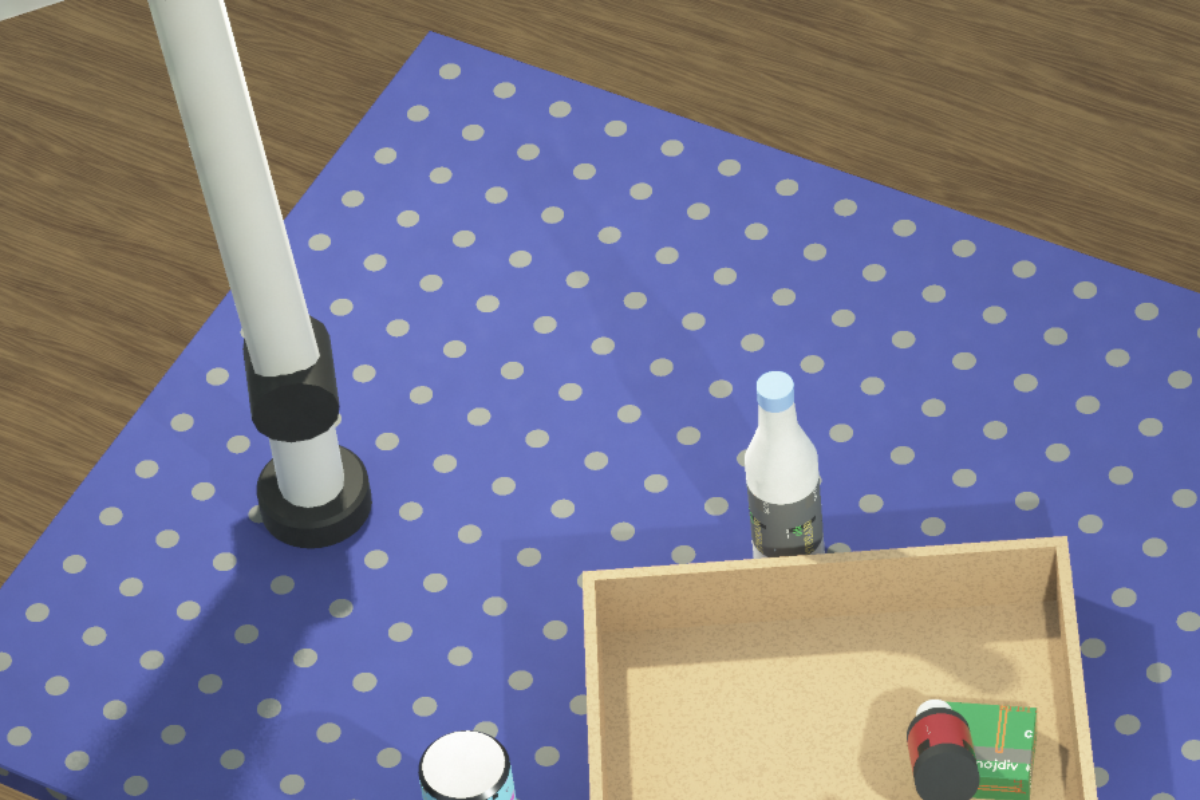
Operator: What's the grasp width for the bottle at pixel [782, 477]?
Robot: 0.06 m.
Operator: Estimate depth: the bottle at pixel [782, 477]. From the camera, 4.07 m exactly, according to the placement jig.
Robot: 4.07 m.
